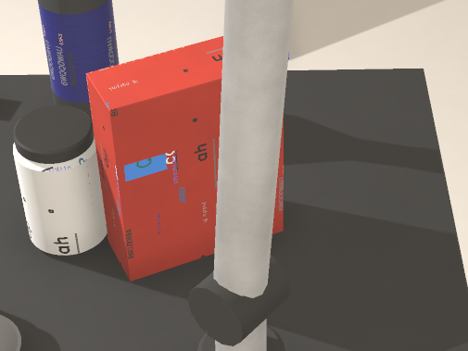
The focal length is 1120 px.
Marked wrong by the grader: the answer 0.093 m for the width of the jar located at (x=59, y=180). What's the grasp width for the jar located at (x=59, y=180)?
The span of the jar located at (x=59, y=180) from edge to edge is 0.074 m.

